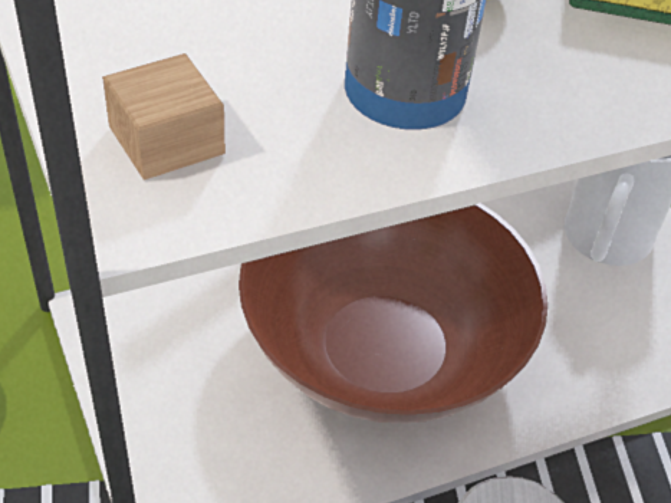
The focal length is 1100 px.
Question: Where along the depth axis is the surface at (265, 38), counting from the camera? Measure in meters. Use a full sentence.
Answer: The camera is separated from the surface at (265, 38) by 0.514 metres.

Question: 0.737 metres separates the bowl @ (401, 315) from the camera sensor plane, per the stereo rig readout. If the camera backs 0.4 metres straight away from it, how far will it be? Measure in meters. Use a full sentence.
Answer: Going by the figure you gave, it's 1.137 metres.

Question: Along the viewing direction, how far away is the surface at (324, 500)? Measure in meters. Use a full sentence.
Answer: Relative to the camera, the surface at (324, 500) sits at a depth of 0.643 metres.

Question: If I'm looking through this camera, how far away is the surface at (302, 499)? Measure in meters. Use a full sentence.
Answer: The range from the camera to the surface at (302, 499) is 0.643 metres.

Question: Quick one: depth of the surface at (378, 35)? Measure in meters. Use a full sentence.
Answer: The camera sees the surface at (378, 35) at a depth of 0.449 metres.

